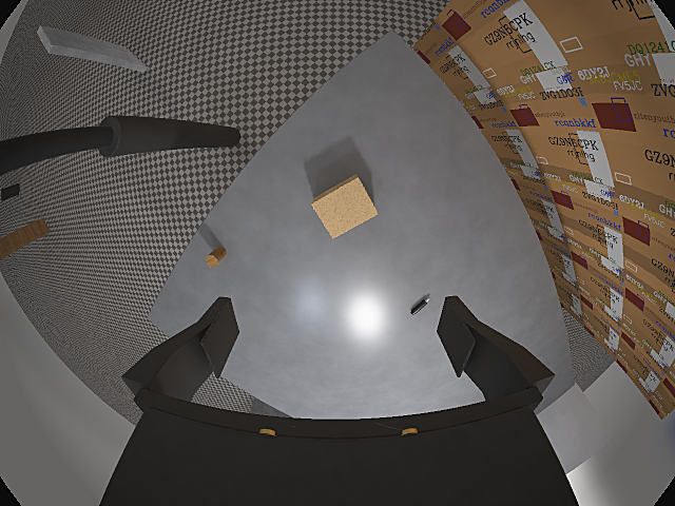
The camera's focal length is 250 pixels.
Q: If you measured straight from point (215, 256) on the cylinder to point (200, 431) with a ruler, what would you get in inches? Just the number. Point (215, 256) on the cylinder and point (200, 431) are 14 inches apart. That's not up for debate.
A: 14
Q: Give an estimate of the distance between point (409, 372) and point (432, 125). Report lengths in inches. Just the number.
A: 19.3
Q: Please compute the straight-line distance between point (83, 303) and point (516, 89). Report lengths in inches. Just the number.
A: 102.9
